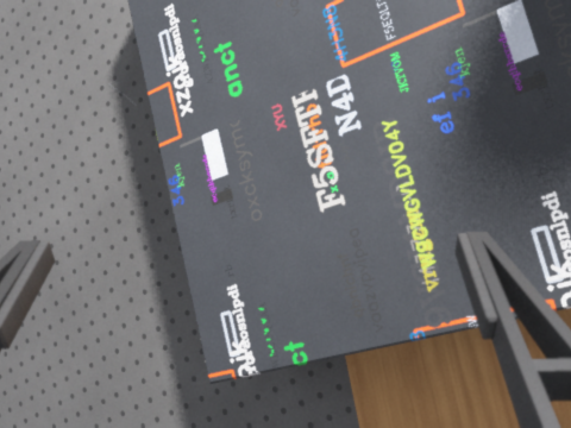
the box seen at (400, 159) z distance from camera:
167 mm.
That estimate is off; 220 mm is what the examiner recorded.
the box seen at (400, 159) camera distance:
220 mm.
